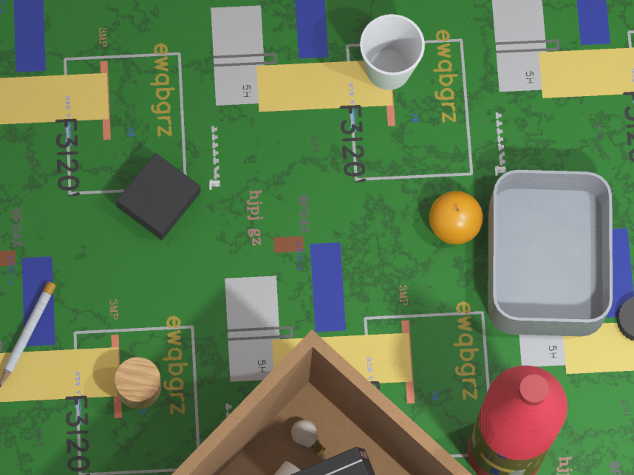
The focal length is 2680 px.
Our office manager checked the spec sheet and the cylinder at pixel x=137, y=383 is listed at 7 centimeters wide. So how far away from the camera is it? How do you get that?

Real size ≈ 7.0 cm (as stated)
Endpoints: (114, 382), (160, 382)
Size in the image = 160 − 114 = 46 px
Distance from the camera = focal length × real size ÷ size in the image = 2680 × 7.0 ÷ 46 = 407.8 cm
